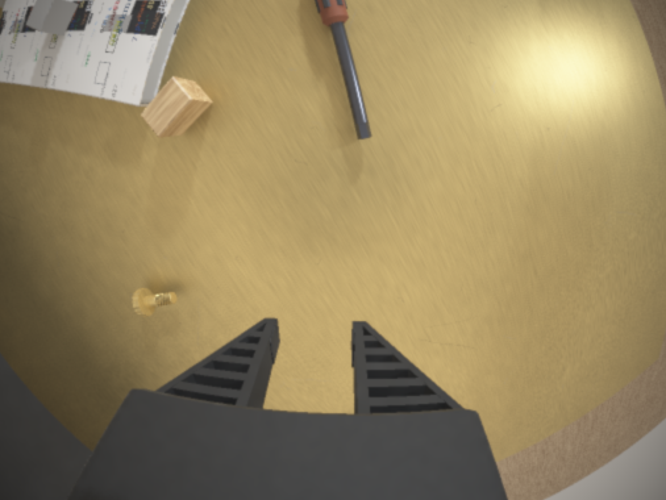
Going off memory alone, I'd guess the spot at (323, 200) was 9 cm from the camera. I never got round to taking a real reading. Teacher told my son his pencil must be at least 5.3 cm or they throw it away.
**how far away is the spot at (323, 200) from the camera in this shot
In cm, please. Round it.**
21

